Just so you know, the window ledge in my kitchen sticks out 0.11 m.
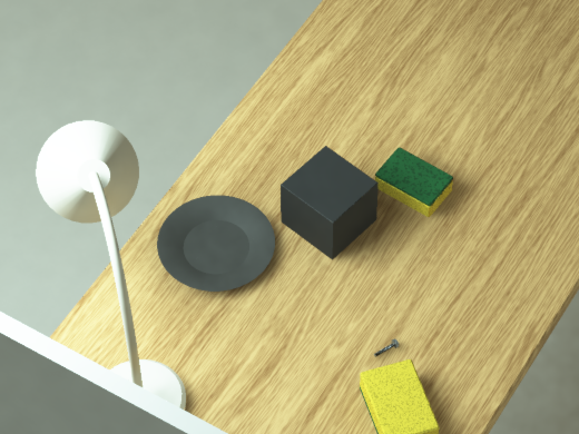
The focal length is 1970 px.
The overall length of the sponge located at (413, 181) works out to 0.1 m.
